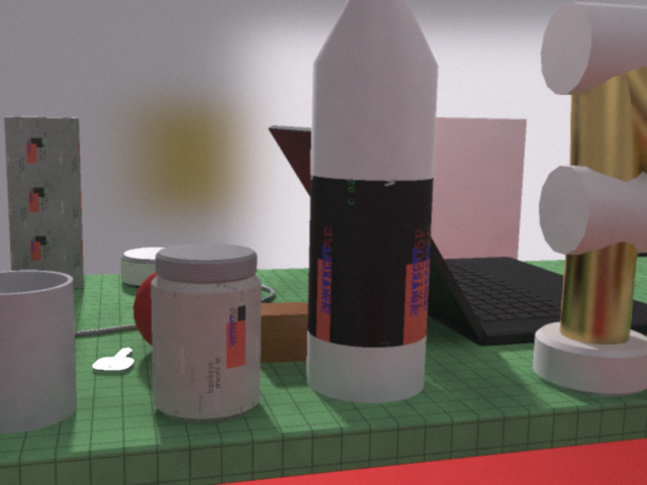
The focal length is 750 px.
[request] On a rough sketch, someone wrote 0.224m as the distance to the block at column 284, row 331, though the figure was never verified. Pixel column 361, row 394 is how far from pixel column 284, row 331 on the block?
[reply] The straight-line distance between pixel column 284, row 331 on the block and pixel column 361, row 394 is 0.104m.
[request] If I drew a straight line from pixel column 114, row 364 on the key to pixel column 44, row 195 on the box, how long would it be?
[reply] In the real scene, pixel column 114, row 364 on the key and pixel column 44, row 195 on the box are separated by 0.307m, point to point.
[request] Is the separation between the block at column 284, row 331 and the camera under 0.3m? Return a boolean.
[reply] False
